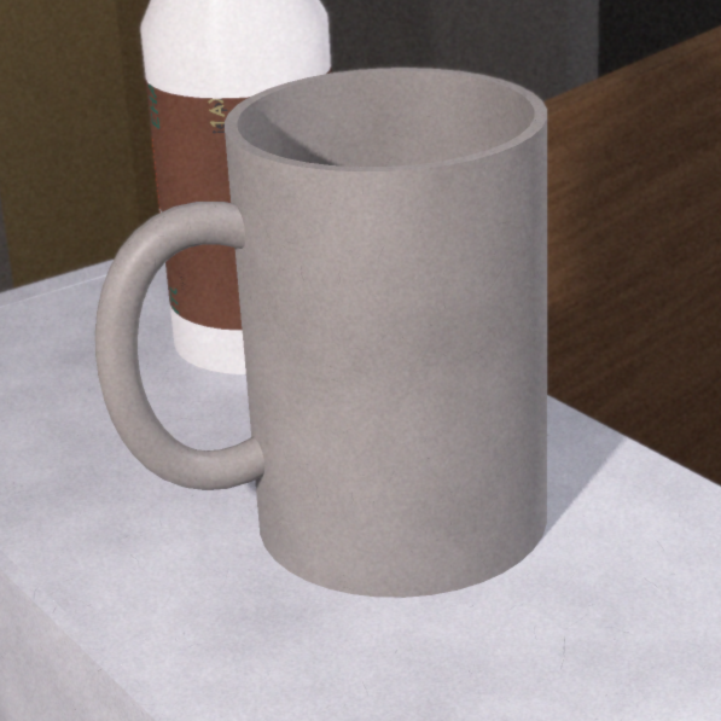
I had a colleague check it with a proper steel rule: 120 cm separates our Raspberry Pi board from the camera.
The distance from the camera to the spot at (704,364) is 139.2 cm.
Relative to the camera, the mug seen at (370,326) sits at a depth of 39 cm.
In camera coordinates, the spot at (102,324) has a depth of 40.2 cm.
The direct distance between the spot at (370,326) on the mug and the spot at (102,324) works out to 6.3 cm.
